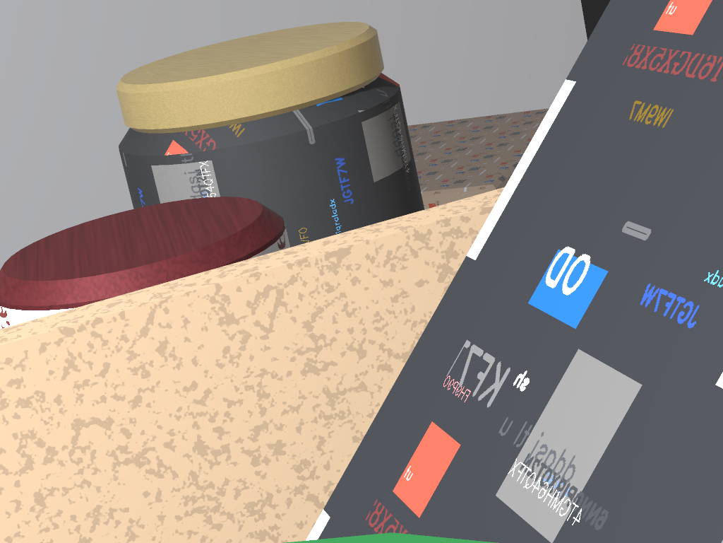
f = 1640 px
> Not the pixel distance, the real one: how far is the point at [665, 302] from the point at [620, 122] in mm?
The distance is about 46mm.
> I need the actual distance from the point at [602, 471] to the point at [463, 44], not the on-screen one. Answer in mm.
Somewhere around 3085mm.
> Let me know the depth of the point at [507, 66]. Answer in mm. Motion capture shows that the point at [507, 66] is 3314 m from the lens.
It looks closer to 3314mm, so I'd double-check that 3314 m.
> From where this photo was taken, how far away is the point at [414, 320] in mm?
About 328mm.
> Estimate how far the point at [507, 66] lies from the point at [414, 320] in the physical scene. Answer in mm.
About 3030mm apart.
